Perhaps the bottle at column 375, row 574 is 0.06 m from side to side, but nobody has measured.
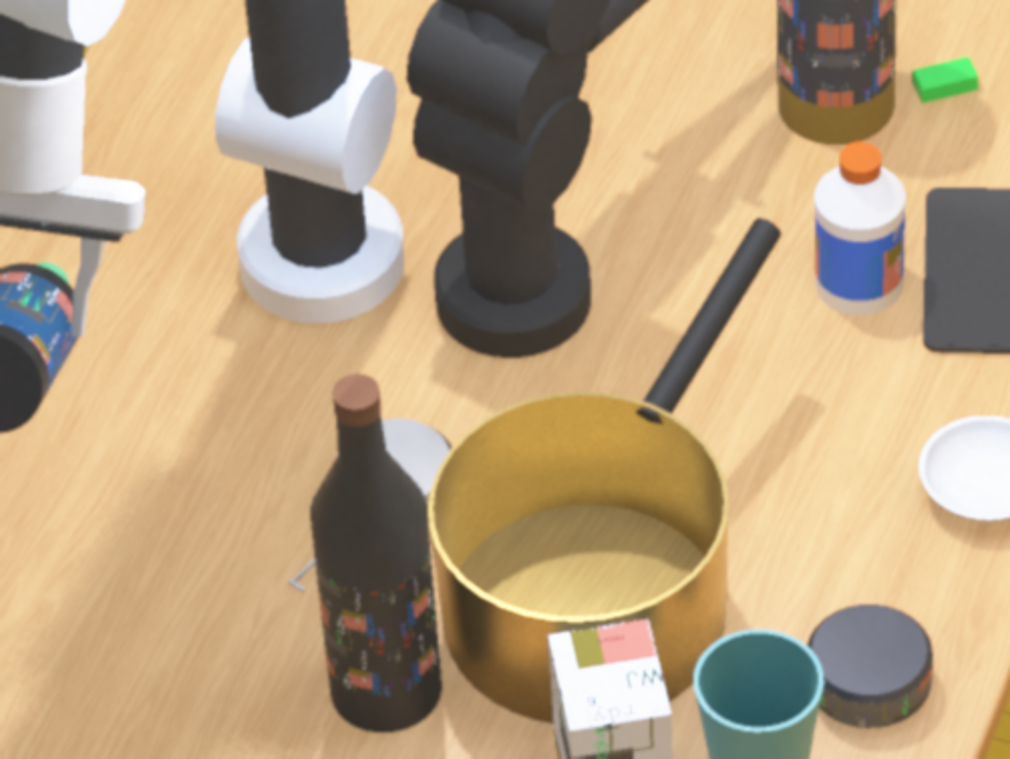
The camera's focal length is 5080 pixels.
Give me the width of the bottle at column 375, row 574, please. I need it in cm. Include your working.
Distance ~ 329.4 cm
Edge pixels: (313, 559), (430, 548)
Size in pixels = sqrt((430 - 313)**2 + (559 - 548)**2) = 118 px
Actual size = distance * size in pixels / focal length = 329.4 * 118 / 5080 = 7.7 cm
